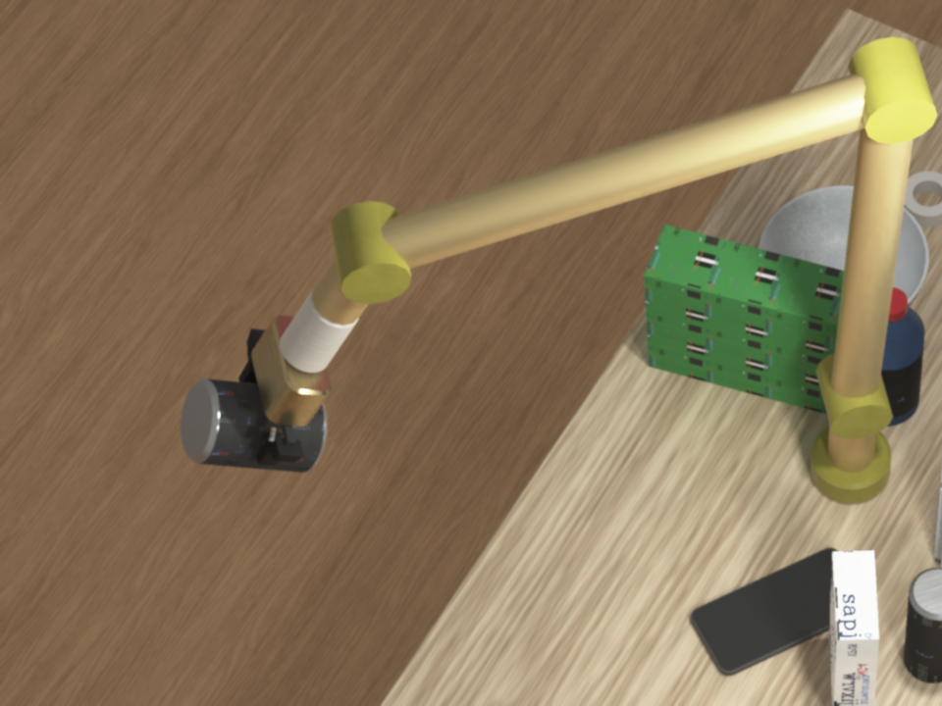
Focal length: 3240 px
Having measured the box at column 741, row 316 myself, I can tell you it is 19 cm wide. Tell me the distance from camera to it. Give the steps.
Physical size = 19.0 cm (as stated)
Endpoints: (645, 293), (835, 342)
Size in the image = √((835 − 645)² + (342 − 293)²) = 196 px
Distance from the camera = focal length × physical size ÷ size in the image = 3240 × 19.0 ÷ 196 = 314.1 cm
